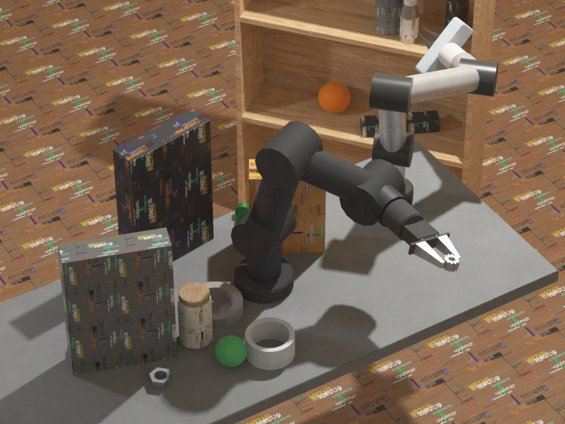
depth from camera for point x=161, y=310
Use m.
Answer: About 3.77m
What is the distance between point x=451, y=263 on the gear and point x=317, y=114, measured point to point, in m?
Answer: About 1.44m
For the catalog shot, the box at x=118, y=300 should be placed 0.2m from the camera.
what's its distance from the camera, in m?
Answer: About 3.73m
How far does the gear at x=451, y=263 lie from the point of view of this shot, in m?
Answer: About 3.68m
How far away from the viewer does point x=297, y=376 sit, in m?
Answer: About 3.82m
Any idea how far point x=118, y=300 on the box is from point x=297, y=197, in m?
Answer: About 0.47m
